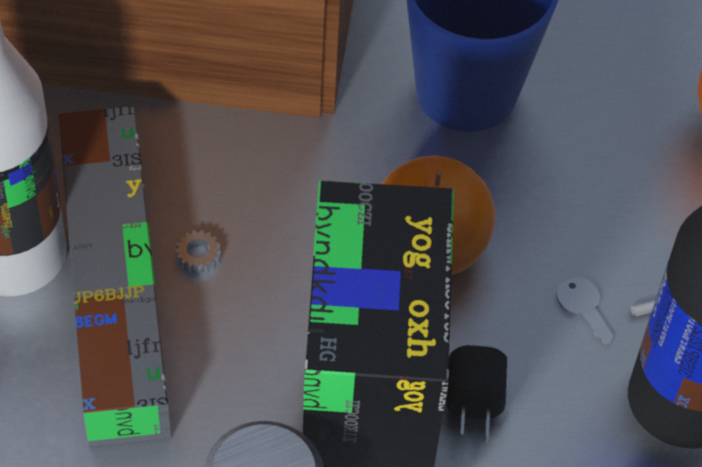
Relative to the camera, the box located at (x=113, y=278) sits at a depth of 1.012 m.
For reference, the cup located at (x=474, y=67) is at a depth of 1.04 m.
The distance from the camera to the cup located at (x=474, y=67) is 1.04 m.
